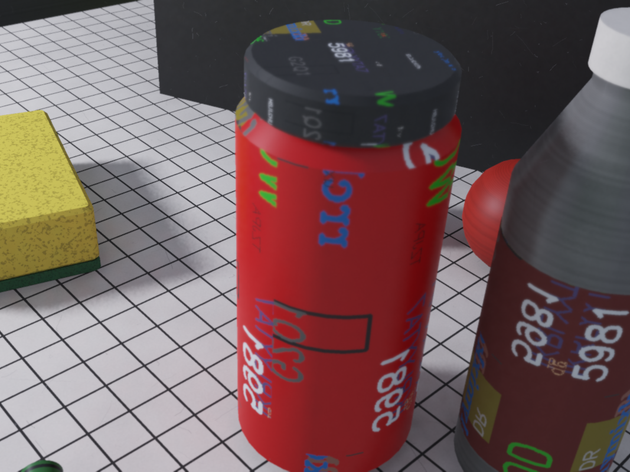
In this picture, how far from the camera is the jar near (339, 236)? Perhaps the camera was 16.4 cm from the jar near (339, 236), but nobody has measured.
21.7 cm.
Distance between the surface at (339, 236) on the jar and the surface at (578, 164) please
Roughly 6.9 cm.
